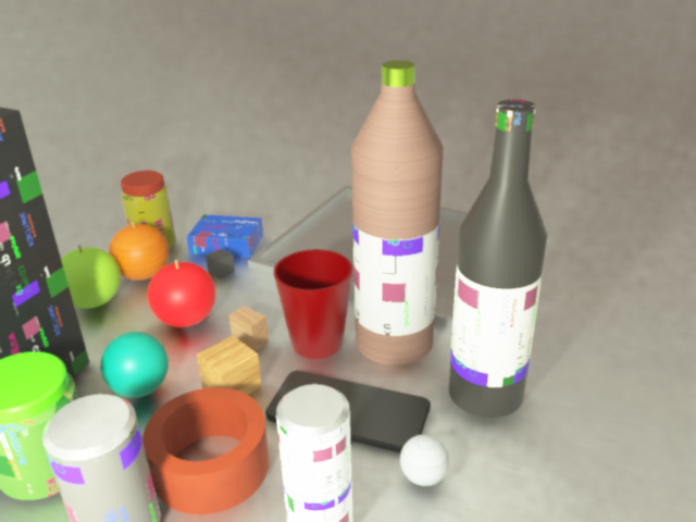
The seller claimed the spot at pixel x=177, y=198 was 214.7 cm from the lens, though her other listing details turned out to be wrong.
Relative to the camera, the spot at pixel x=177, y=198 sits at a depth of 110.8 cm.
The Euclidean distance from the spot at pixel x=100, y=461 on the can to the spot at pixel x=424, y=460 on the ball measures 25.8 cm.
